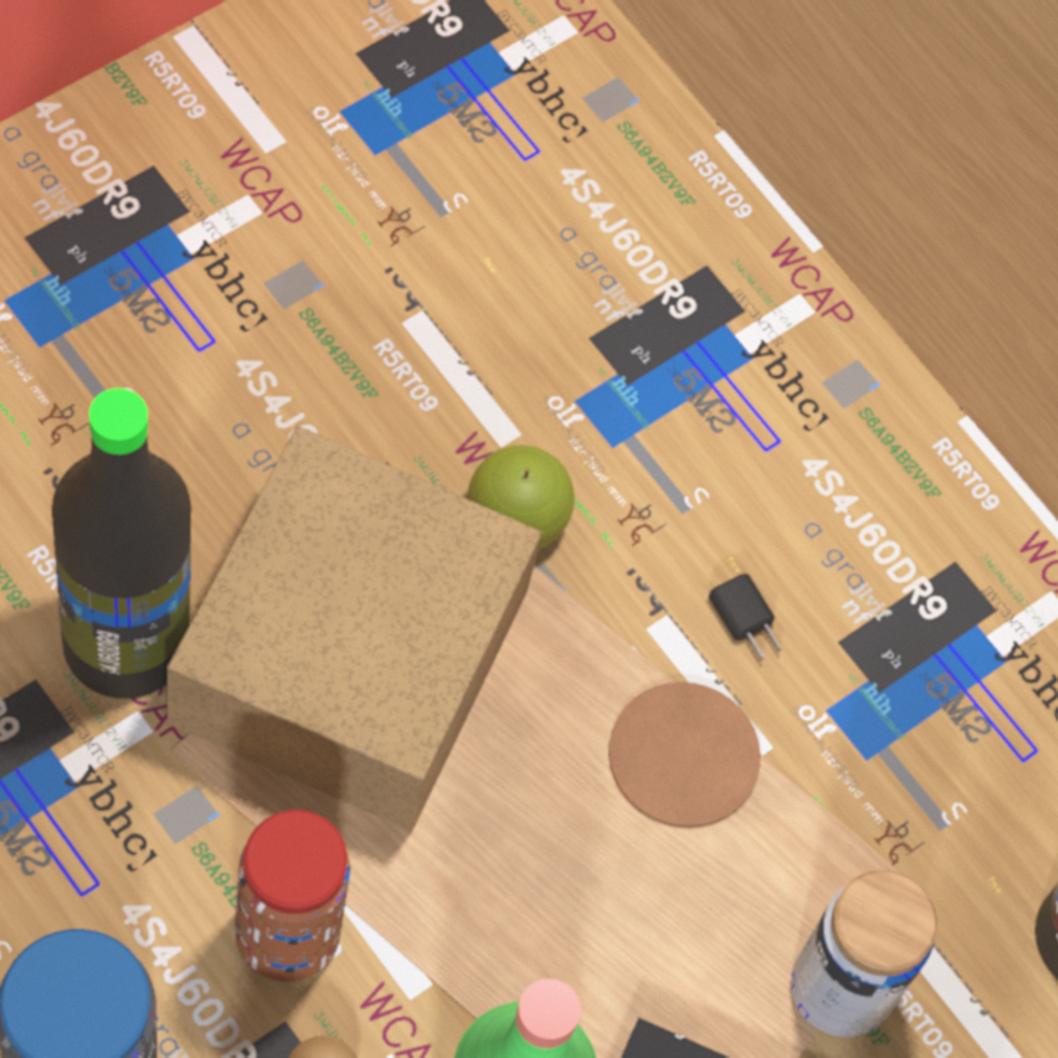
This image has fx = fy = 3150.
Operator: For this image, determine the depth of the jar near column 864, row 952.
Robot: 1.74 m
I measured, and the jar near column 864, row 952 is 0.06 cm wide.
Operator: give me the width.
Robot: That 0.06 cm doesn't fit this picture. I'd estimate 0.06 m.
